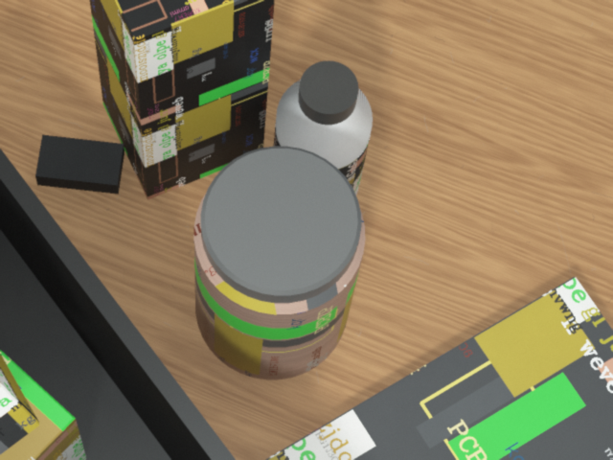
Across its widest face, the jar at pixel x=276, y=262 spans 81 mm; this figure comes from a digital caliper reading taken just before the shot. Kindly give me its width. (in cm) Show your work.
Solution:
Physical size = 8.1 cm (as stated)
So the width is 8.1 cm.
